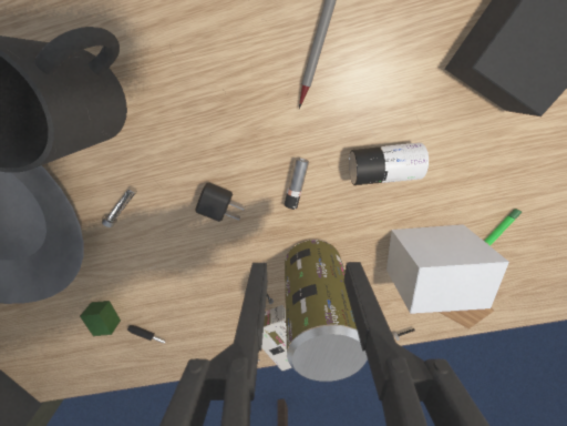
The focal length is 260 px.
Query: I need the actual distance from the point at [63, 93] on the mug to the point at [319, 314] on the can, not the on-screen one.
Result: About 228 mm.
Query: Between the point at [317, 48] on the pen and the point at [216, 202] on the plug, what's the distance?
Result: About 156 mm.
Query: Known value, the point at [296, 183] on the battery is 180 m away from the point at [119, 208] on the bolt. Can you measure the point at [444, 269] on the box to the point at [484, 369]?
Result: About 1817 mm.
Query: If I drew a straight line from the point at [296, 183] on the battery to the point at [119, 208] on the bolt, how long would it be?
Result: 180 m can't be right. It looks like about 181 mm.
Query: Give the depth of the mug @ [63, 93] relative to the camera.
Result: About 164 mm.
